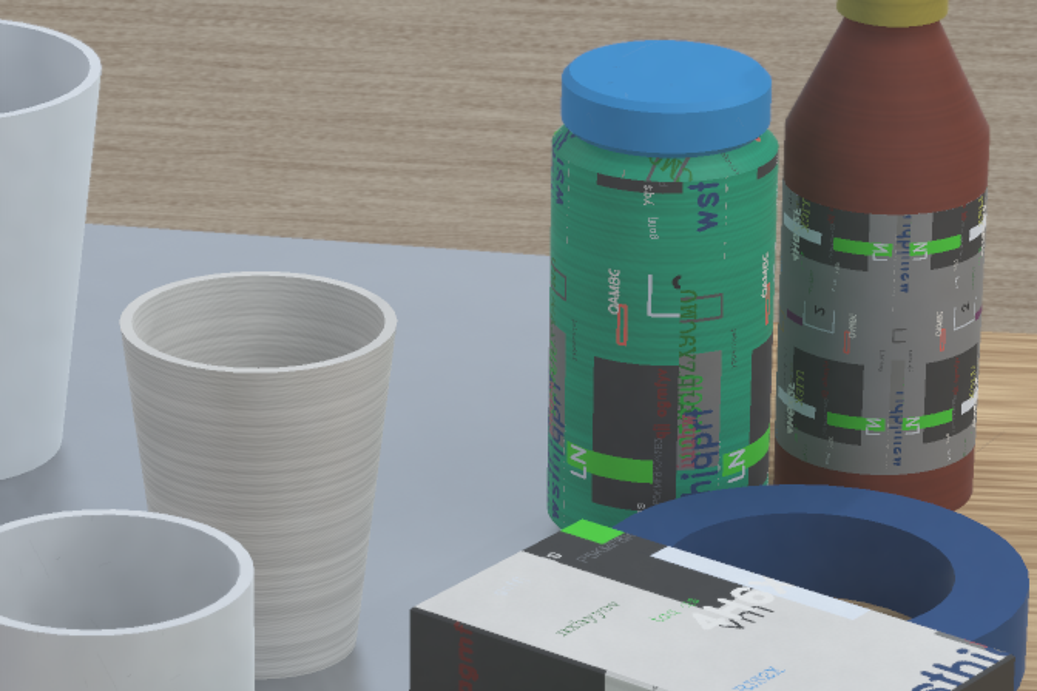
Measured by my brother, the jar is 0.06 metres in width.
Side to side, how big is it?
0.06 metres.
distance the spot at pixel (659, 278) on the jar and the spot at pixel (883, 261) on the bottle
Approximately 0.07 metres.
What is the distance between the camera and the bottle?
Approximately 1.45 metres.
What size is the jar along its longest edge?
Approximately 0.12 metres.
